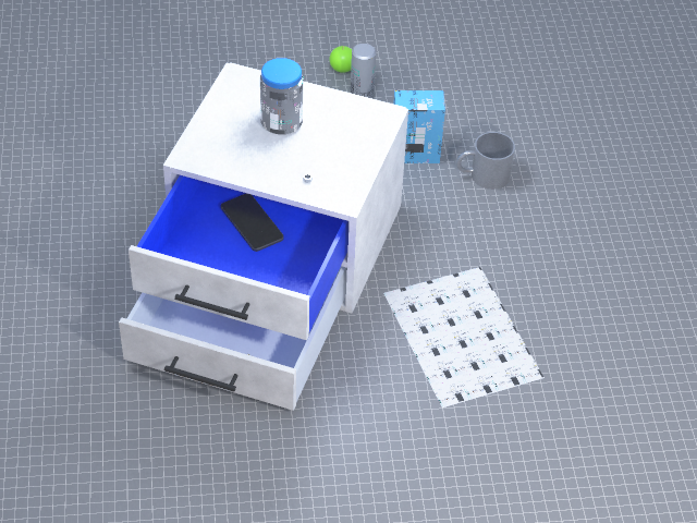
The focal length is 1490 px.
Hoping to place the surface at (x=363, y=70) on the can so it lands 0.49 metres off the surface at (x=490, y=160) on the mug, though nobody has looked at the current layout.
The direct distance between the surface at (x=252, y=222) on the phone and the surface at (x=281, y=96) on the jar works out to 0.25 metres.
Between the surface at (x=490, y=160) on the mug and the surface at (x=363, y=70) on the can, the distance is 0.37 metres.
